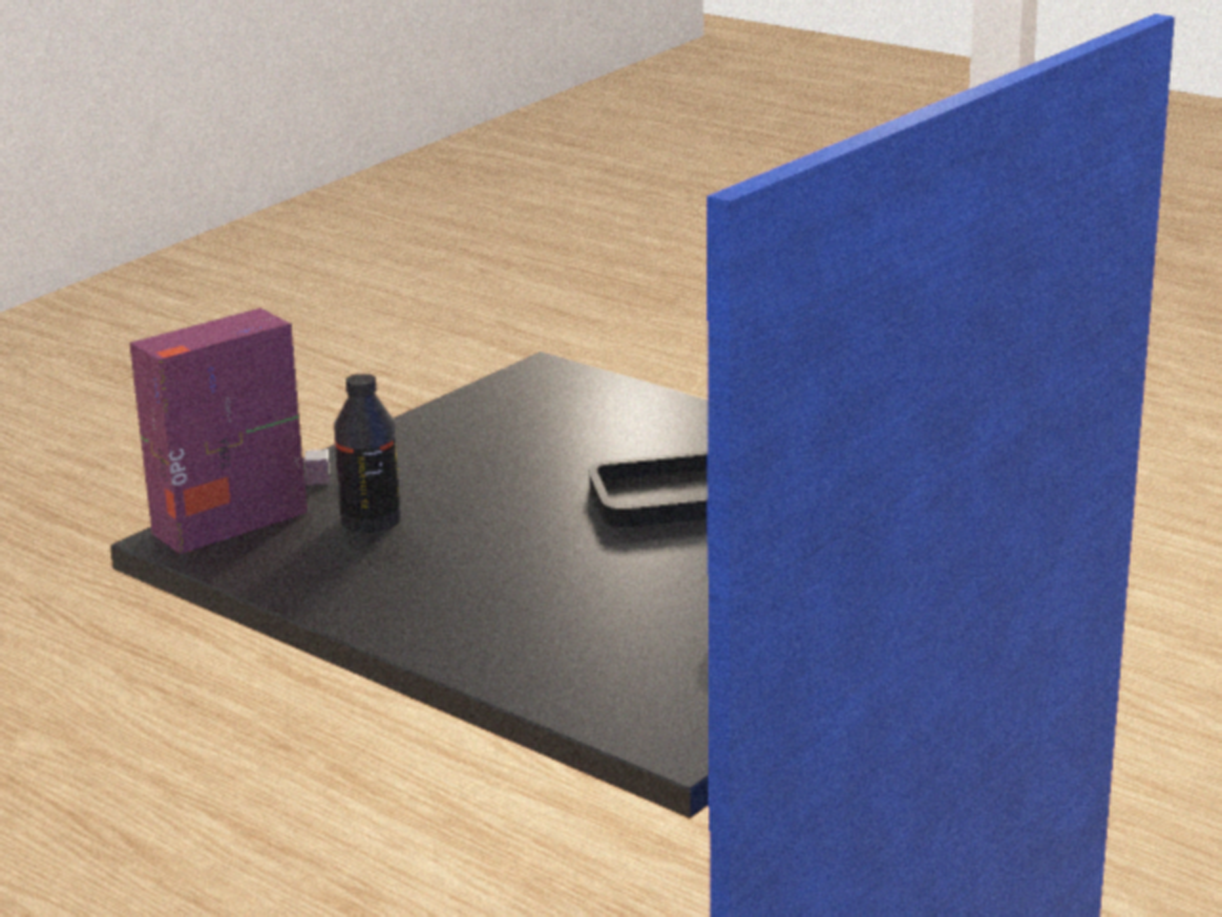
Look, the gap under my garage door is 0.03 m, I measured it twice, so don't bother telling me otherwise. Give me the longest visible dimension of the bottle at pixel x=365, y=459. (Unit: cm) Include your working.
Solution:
Depth ≈ 217.7 cm
Edge pixels: (360, 373), (371, 531)
Apparent span = √((371 − 360)² + (531 − 373)²) = 158 px
Focal length ≈ 2240 px
Real span = depth × apparent span / focal length = 217.7 × 158 / 2240 = 15.4 cm
